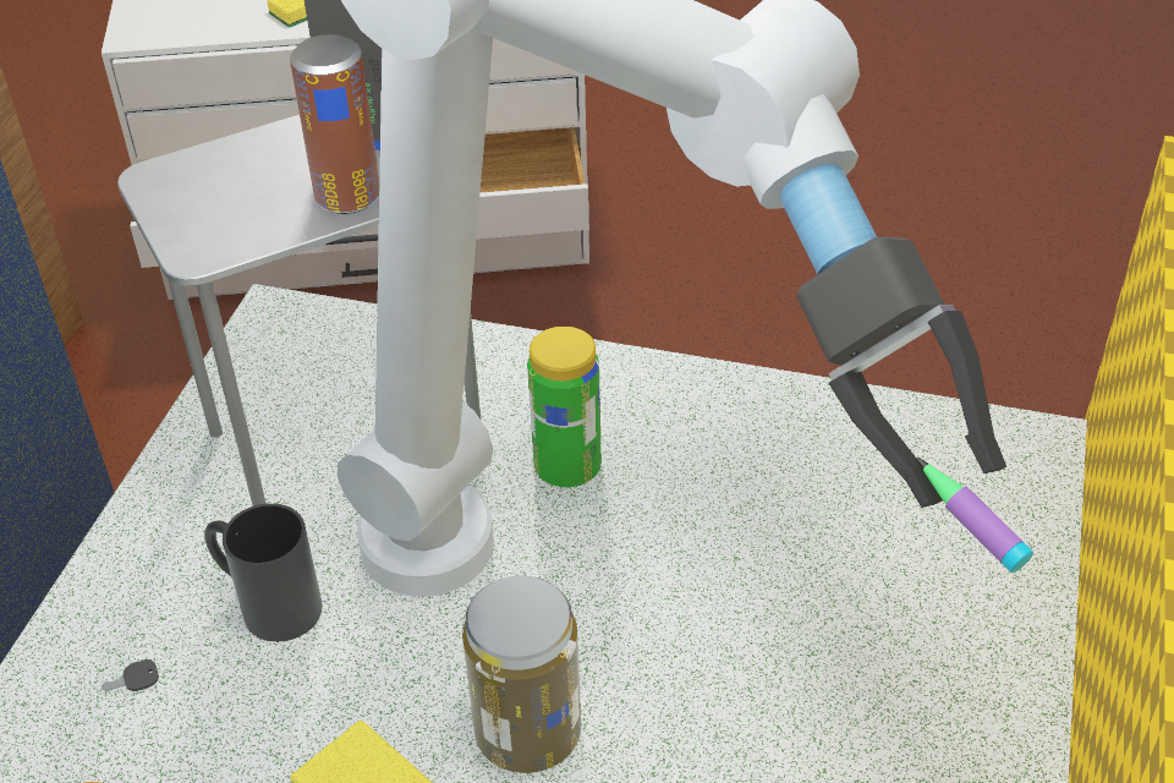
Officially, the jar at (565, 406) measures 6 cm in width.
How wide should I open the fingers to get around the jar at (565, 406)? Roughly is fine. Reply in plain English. 6 cm
